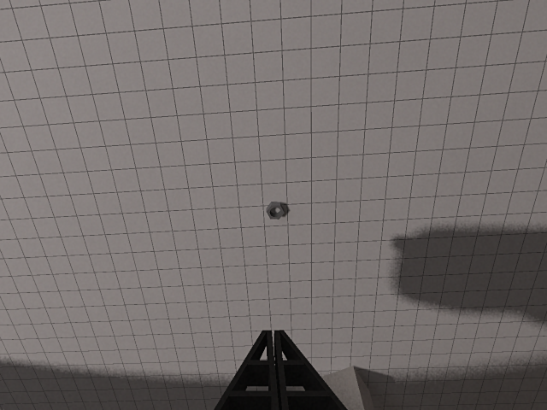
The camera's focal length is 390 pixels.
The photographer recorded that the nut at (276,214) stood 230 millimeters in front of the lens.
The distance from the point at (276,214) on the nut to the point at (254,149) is 41 millimeters.
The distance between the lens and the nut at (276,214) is 230 millimeters.
